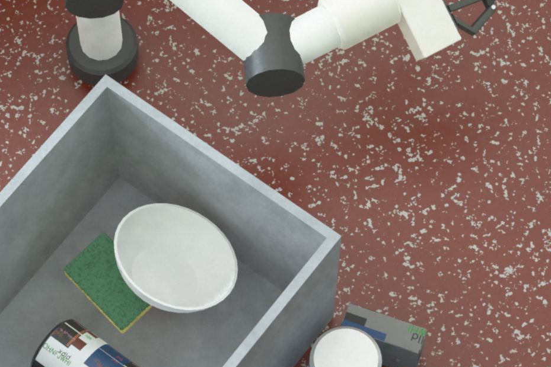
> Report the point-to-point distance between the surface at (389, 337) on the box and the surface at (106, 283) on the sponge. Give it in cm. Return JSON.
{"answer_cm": 30}
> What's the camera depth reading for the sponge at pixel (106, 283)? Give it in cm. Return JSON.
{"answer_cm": 215}
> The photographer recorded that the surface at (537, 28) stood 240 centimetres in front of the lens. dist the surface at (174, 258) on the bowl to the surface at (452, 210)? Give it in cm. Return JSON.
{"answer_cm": 33}
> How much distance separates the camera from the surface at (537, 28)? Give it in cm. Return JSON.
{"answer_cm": 240}
